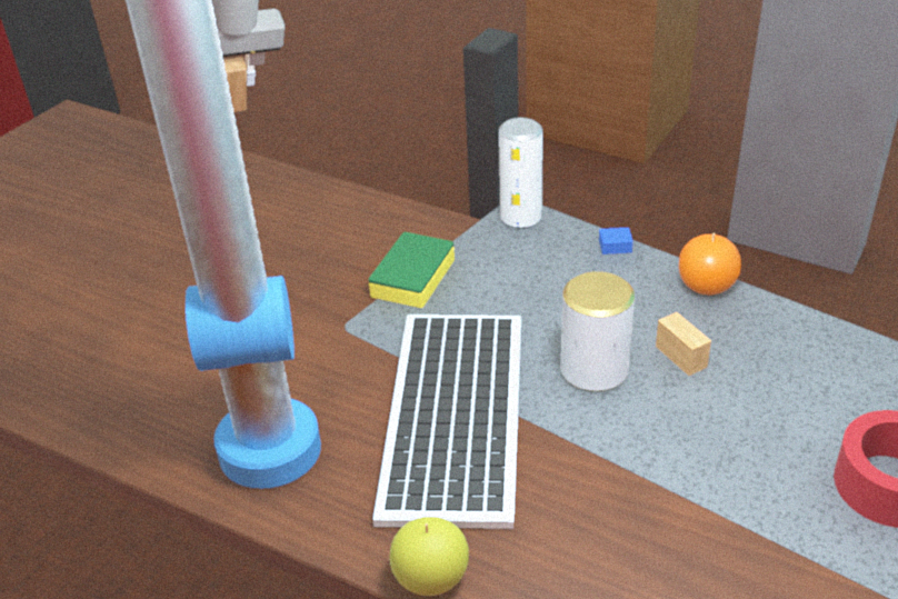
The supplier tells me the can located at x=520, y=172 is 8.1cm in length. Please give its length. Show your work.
Physical size: about 8.1 cm (from the question)
No estimate is needed, so the answer is 8.1 cm.
